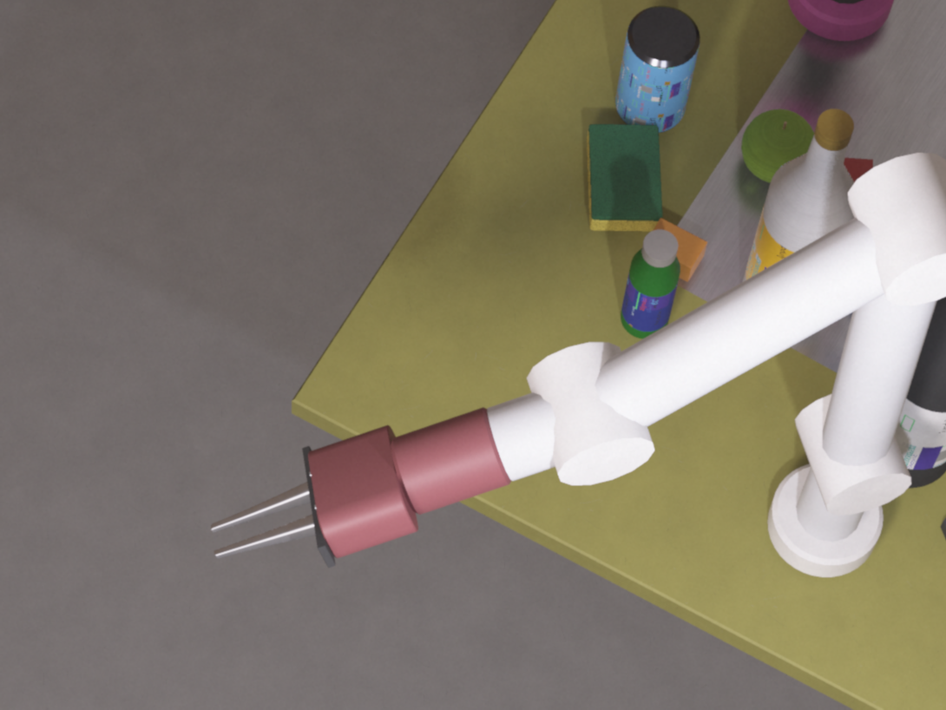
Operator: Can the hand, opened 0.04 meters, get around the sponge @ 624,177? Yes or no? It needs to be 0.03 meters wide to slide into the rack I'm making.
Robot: no
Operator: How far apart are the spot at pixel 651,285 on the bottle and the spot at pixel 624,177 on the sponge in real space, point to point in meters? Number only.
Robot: 0.17
